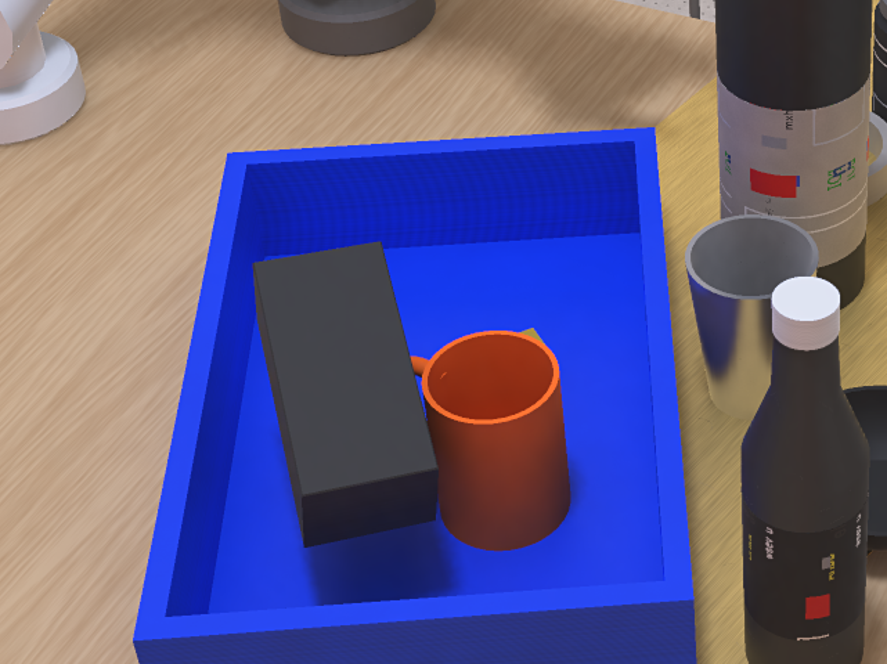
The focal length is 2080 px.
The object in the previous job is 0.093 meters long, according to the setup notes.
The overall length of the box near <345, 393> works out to 0.147 meters.
